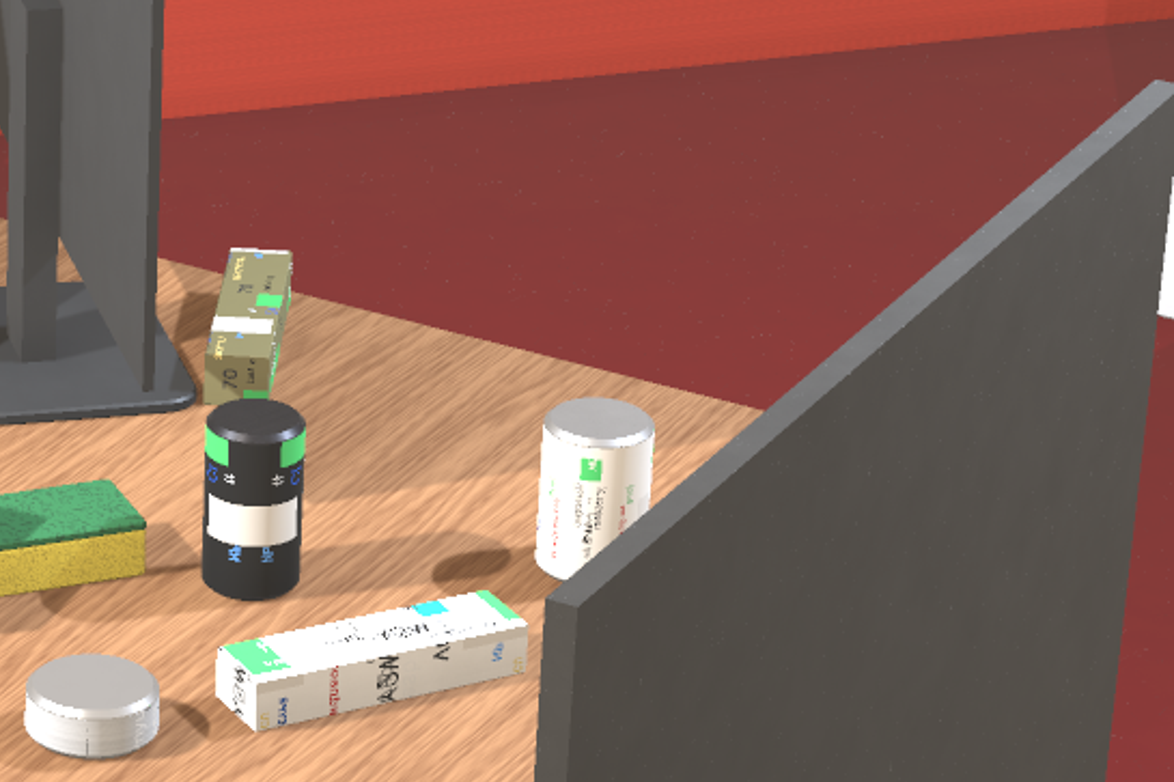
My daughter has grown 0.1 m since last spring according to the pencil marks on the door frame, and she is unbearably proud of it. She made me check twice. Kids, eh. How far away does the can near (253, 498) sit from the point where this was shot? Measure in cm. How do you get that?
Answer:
Real span ≈ 6.5 cm
Opposite edges: (203, 498), (302, 501)
Span in pixels = √((302 − 203)² + (501 − 498)²) = 99 px
Focal length ≈ 5750 px
Distance = focal length × real span ÷ span in pixels = 5750 × 6.5 ÷ 99 = 377.5 cm
